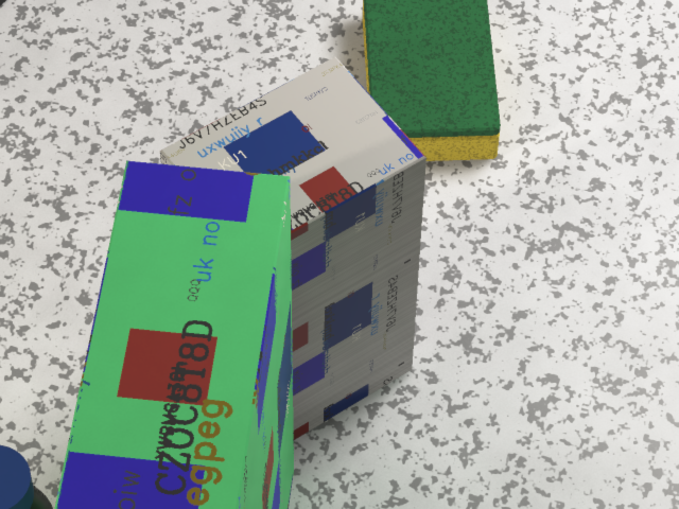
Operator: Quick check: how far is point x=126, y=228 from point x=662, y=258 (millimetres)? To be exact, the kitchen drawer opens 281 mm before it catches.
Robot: about 350 mm
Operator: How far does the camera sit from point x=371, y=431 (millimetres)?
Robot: about 1038 mm
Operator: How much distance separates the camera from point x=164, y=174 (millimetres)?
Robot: about 843 mm
